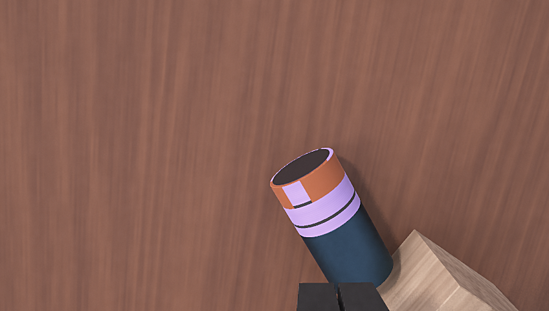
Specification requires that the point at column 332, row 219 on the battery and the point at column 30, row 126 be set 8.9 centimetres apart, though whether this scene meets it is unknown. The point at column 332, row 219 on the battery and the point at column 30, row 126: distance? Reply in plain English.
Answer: ~11.8 centimetres
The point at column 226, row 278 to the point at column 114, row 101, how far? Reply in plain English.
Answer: It comes to 8.5 centimetres.
